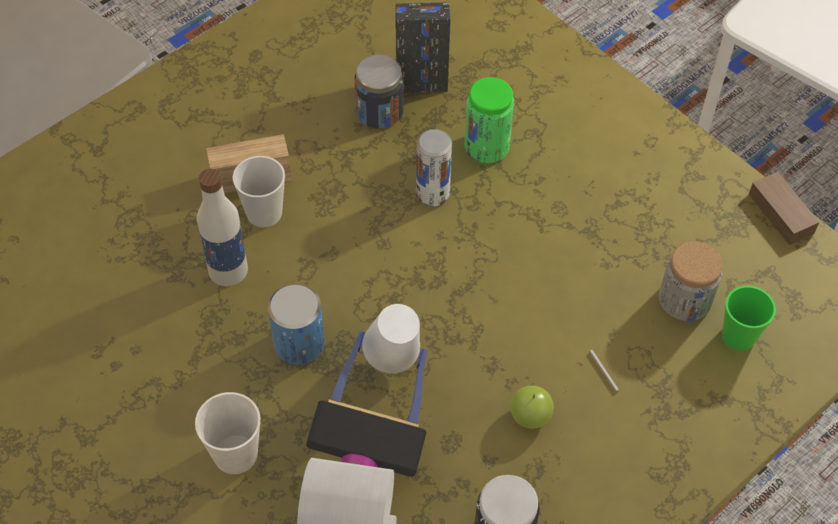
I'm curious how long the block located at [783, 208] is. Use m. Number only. 0.12
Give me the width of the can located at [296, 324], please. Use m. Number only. 0.07
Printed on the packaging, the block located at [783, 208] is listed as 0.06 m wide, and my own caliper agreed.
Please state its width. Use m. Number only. 0.06
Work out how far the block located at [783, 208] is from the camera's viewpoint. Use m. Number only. 2.25
